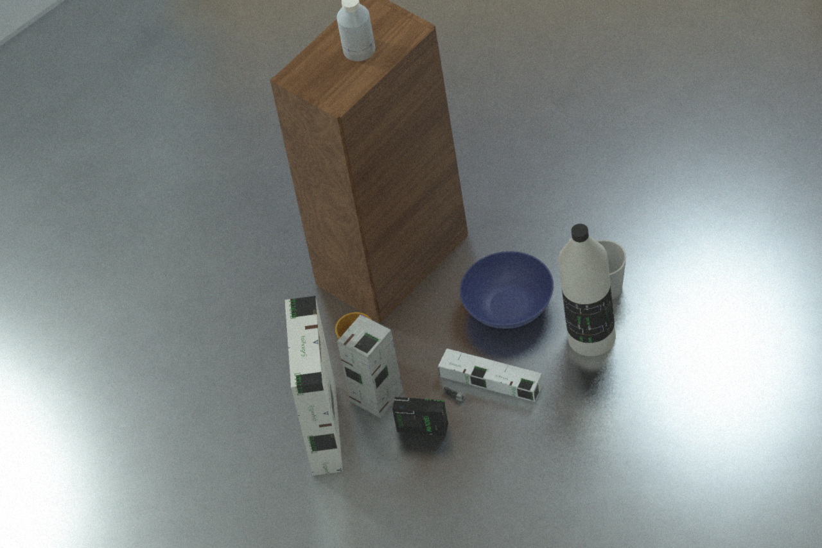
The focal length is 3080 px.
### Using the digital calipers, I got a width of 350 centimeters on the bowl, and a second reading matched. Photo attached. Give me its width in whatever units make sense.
I think there's been a mix-up: it looks like 17 centimeters, not 350 centimeters.

